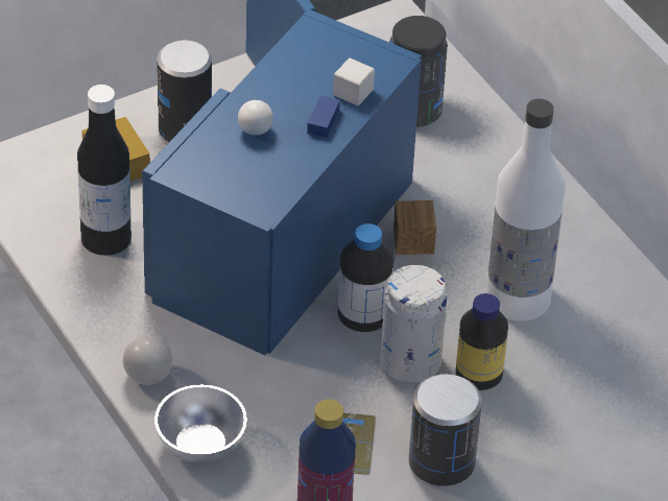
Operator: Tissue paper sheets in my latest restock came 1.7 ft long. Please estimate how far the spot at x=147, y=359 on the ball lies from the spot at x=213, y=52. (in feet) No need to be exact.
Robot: 3 ft
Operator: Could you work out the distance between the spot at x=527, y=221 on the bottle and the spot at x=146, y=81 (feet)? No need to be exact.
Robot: 3 ft
